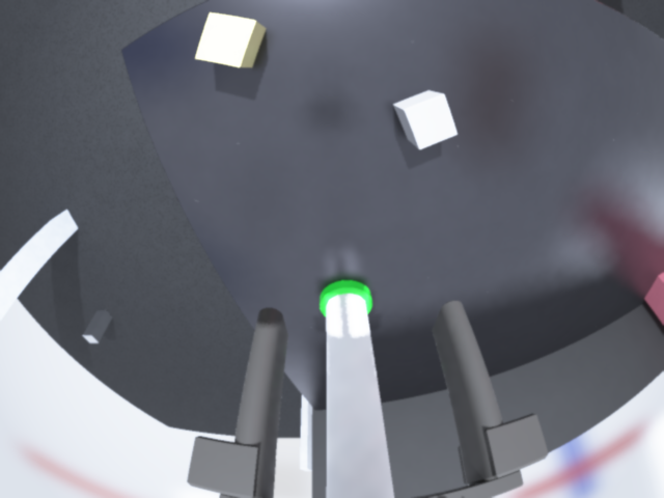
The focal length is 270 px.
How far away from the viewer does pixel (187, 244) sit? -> 1376 mm.
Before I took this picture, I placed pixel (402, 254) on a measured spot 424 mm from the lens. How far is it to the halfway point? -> 212 mm.
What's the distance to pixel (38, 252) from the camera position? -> 936 mm.
